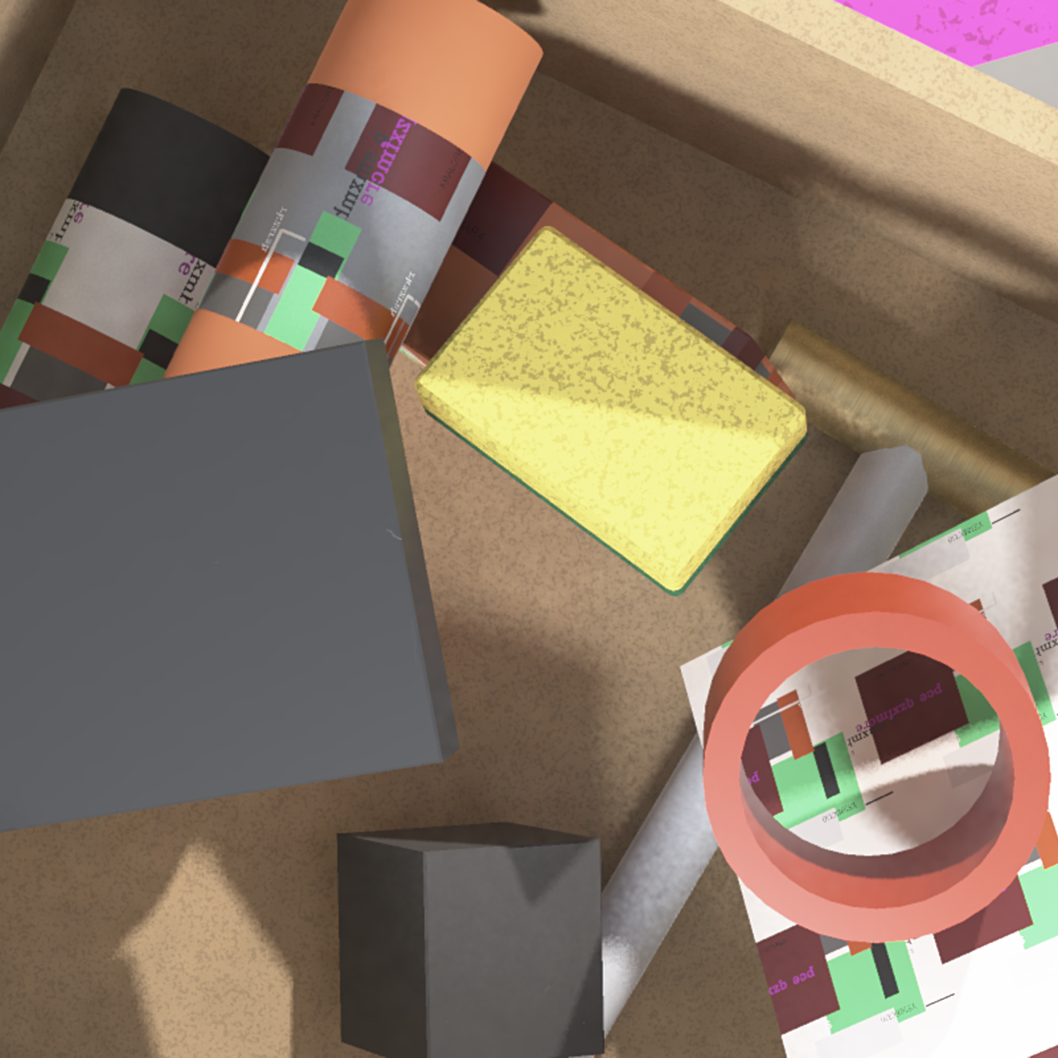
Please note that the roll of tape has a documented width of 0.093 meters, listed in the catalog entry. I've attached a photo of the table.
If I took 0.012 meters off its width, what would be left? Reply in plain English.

That comes to 0.081 meters.

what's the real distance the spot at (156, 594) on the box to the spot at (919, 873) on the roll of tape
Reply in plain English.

I get 0.228 meters.

